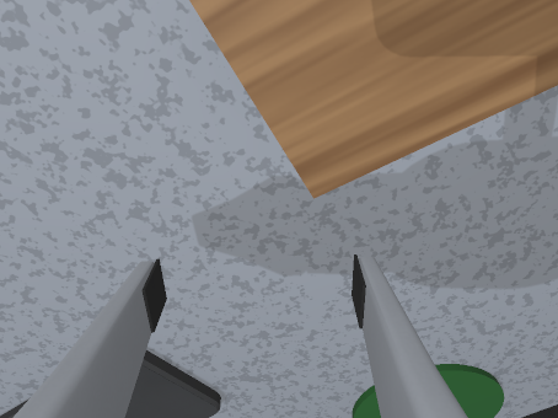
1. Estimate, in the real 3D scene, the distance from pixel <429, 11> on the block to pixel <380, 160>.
28 mm
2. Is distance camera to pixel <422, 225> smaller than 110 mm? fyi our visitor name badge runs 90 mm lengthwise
no
